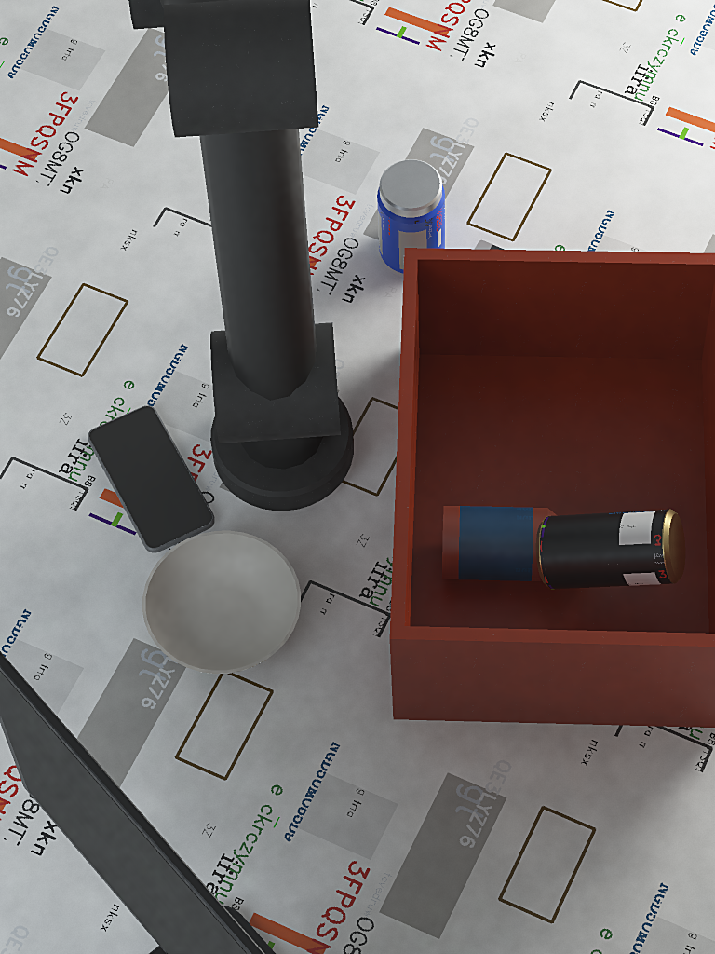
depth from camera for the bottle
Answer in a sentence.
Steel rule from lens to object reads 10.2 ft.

In camera coordinates, the bottle has a depth of 10.2 ft.

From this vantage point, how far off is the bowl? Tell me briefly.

The depth at the bowl is 10.4 ft.

